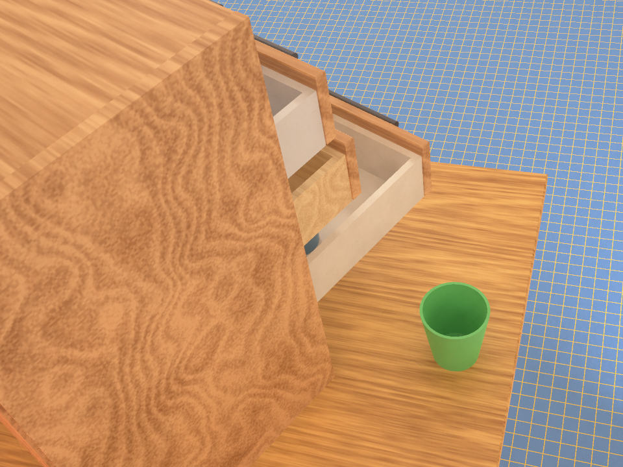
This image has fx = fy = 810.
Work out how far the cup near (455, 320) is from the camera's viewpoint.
88.4 centimetres
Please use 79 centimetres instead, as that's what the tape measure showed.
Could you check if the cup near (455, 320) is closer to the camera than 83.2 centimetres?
yes
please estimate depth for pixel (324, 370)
77.1 centimetres
